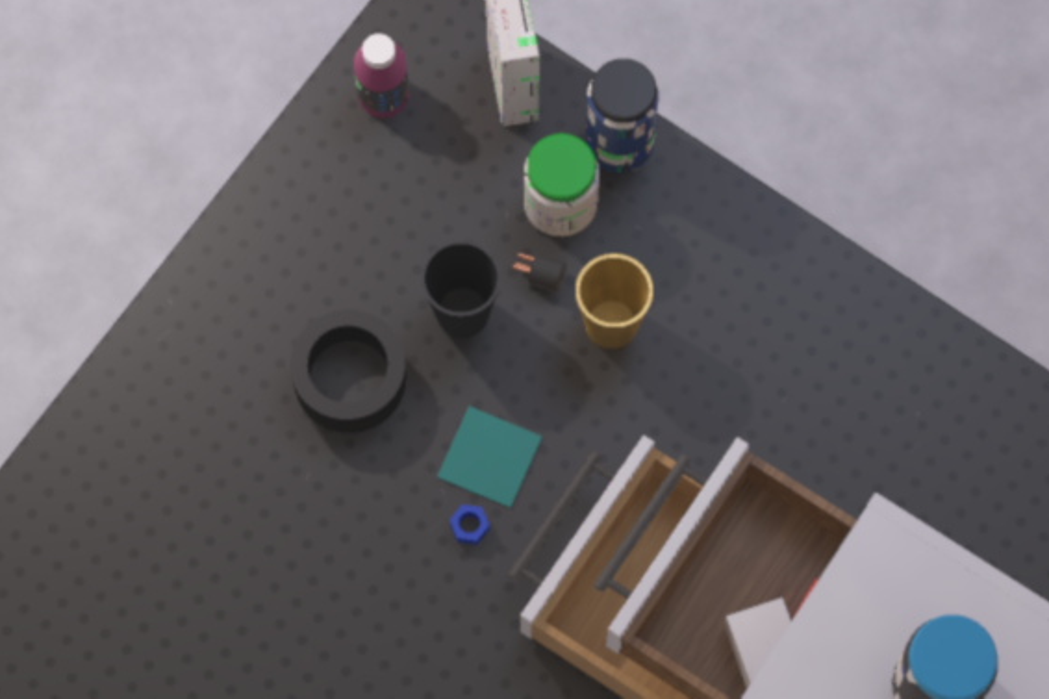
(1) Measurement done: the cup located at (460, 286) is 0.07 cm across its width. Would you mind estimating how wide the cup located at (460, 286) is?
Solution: 0.07 cm can't be right. It looks like about 0.07 m.
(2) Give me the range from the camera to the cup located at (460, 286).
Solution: About 3.13 m.
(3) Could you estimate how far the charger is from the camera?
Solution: About 3.11 m from the camera.
